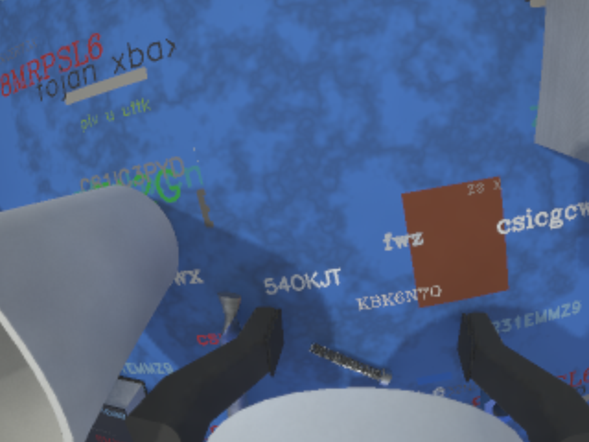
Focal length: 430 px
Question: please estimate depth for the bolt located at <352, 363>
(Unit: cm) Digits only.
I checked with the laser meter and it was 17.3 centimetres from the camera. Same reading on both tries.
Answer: 17.3

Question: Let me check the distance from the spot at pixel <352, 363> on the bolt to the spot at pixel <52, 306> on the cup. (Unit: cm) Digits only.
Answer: 12.3

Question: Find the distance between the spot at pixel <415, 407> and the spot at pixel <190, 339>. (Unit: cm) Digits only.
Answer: 13.7

